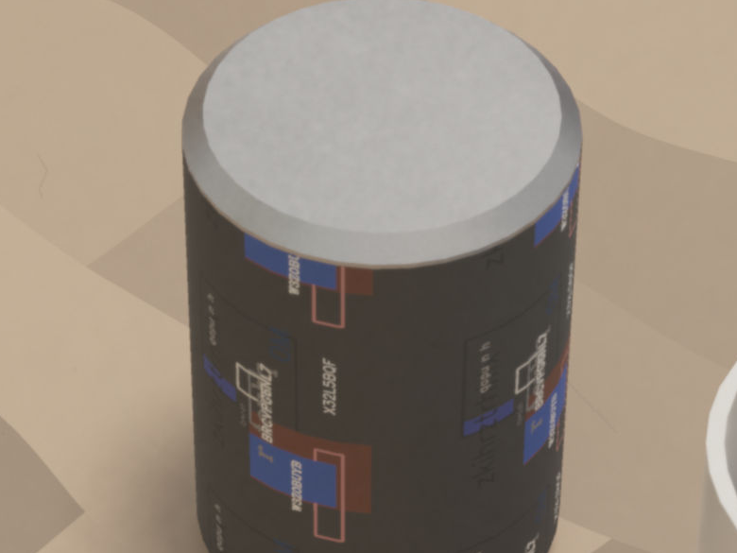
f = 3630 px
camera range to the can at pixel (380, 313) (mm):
653
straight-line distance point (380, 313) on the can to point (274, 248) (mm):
23
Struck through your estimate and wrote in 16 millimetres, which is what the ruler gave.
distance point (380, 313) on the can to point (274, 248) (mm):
16
